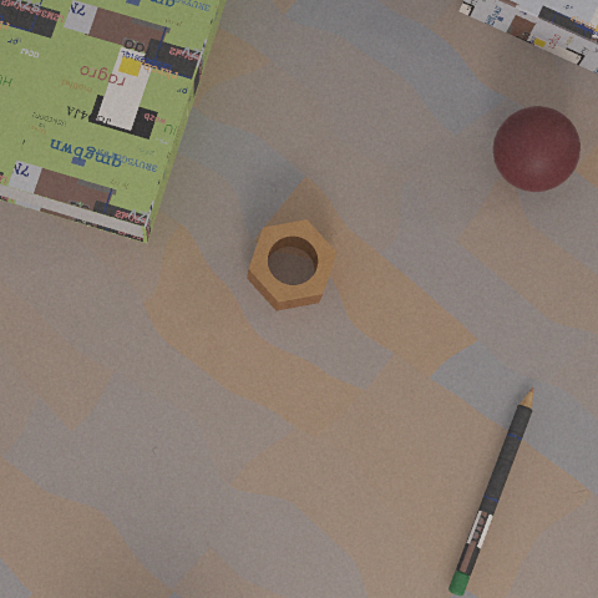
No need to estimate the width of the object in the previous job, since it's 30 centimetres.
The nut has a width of 3.8 centimetres.
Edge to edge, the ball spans 4.1 centimetres.
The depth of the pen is 69.4 centimetres.
